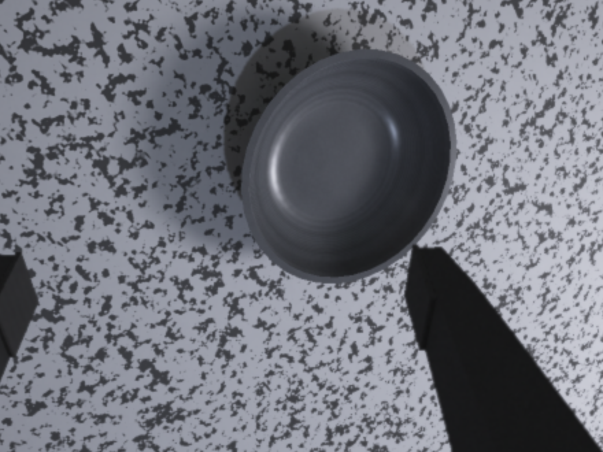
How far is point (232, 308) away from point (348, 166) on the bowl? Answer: 80 millimetres
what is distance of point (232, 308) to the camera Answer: 257 millimetres
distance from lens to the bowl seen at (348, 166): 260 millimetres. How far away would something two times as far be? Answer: 520 millimetres
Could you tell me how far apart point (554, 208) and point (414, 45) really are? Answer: 133 millimetres
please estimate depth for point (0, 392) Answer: 235 millimetres
